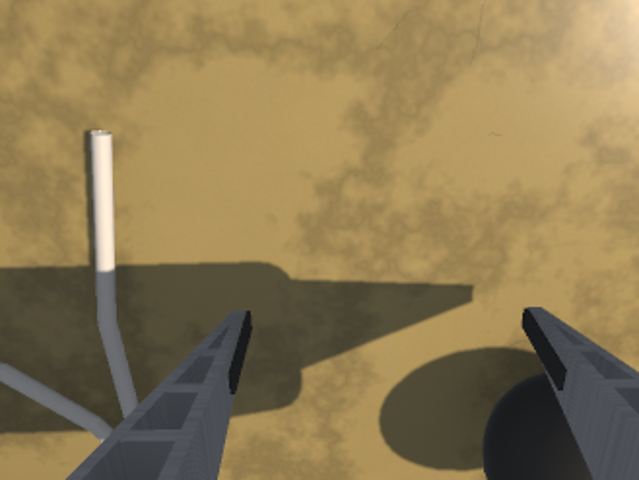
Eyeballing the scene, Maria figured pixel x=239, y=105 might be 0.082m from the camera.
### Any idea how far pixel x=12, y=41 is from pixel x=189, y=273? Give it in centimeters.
5.8 cm.

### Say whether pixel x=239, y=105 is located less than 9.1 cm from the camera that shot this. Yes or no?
No.

